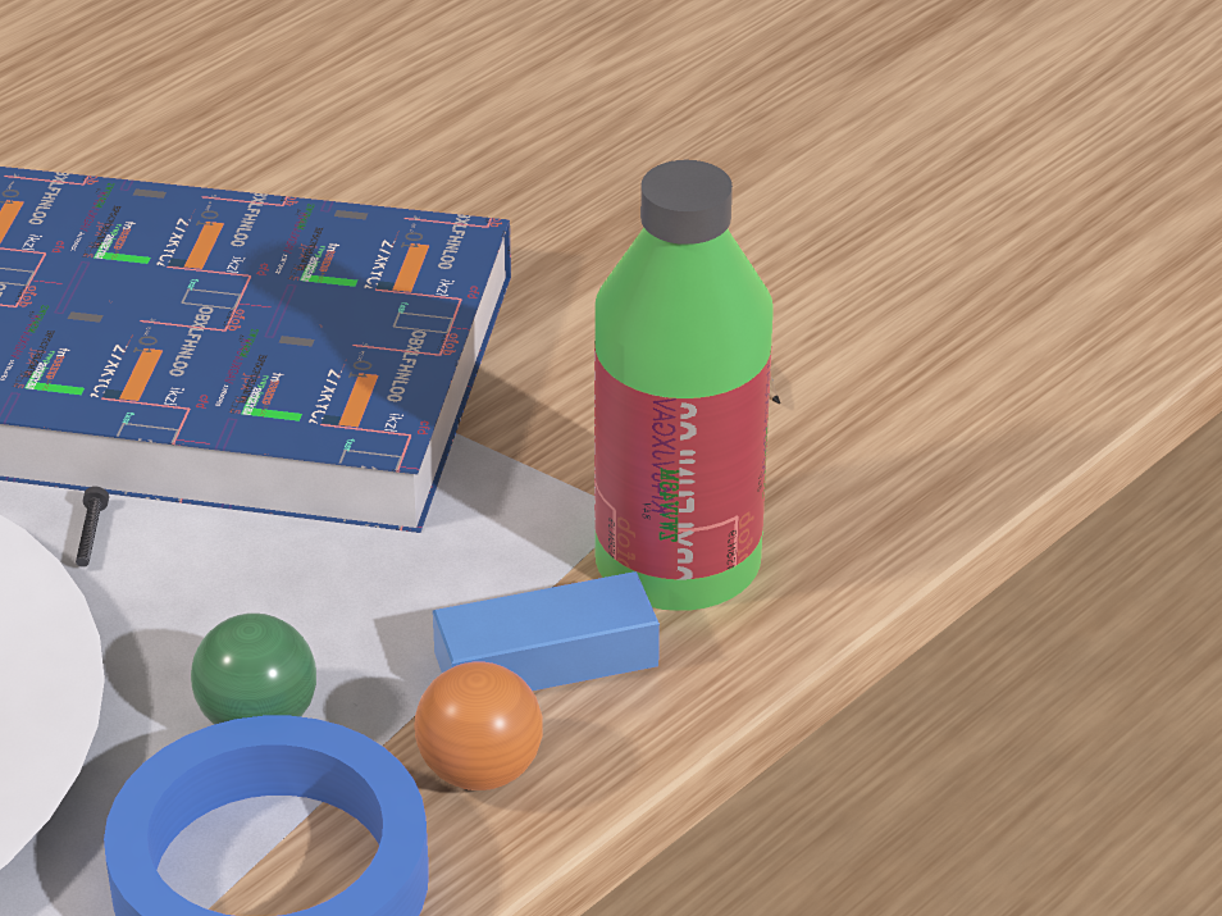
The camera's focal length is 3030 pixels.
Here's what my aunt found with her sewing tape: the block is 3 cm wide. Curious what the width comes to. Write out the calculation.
Actual size: about 3.0 cm (as stated)
No estimate is needed, so the answer is 3.0 cm.
